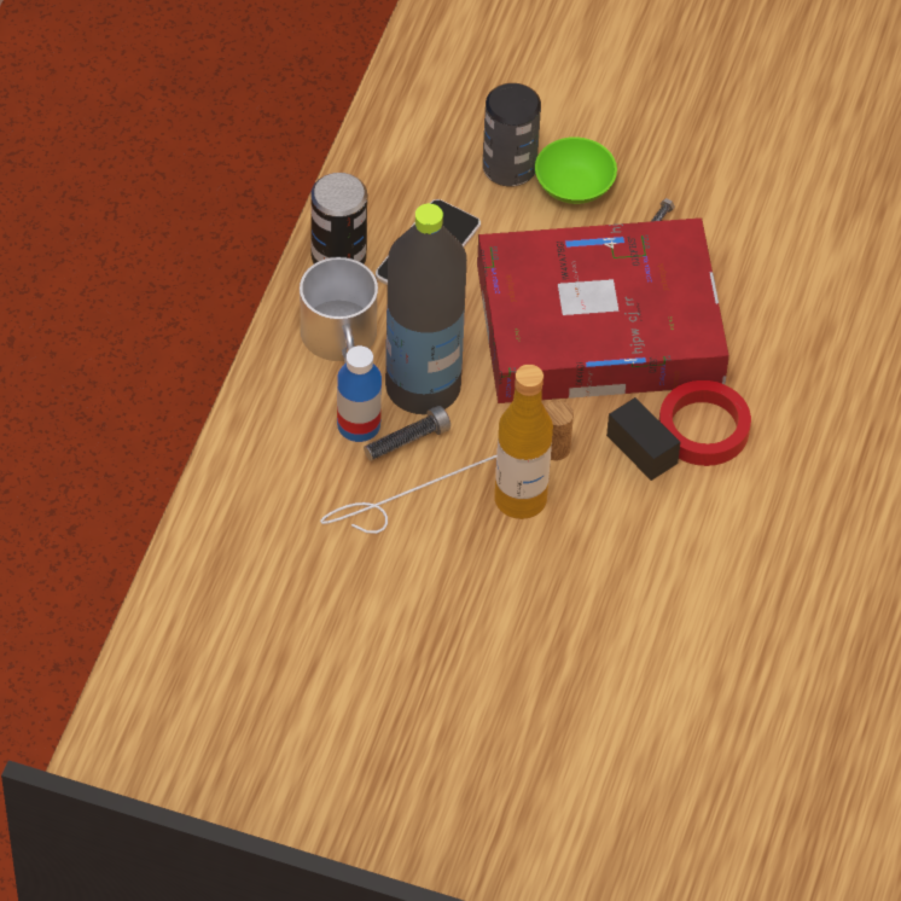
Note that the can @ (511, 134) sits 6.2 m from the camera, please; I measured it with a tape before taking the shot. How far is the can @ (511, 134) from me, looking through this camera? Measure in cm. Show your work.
Depth = 620.0 cm (given)
So the depth is 620.0 cm.
